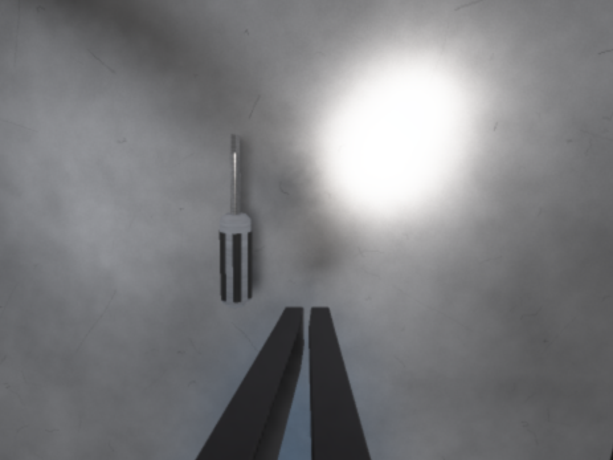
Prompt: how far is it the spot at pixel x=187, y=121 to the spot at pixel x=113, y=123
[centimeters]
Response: About 4.5cm.

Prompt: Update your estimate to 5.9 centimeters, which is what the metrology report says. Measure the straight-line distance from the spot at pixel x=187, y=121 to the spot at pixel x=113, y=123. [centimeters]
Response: 5.9cm.

